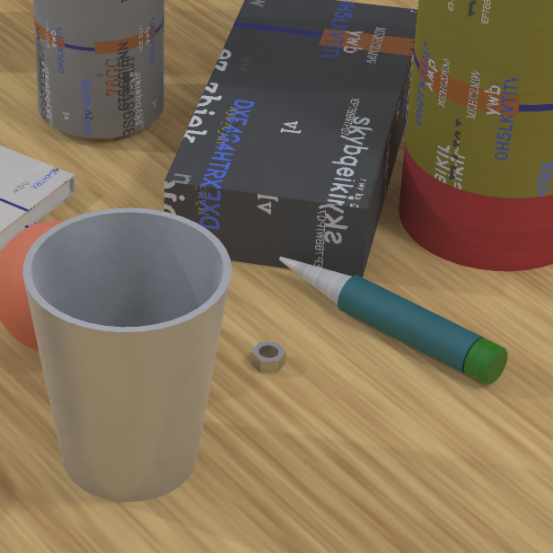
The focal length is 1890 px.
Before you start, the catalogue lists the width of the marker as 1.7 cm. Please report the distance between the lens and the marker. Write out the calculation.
Actual span ~ 1.7 cm (as stated)
Opposite edges: (382, 331), (400, 296)
Apparent span = sqrt((400 - 382)**2 + (331 - 296)**2) = 39 px
Depth = focal length * actual span / apparent span = 1890 * 1.7 / 39 = 82.4 cm
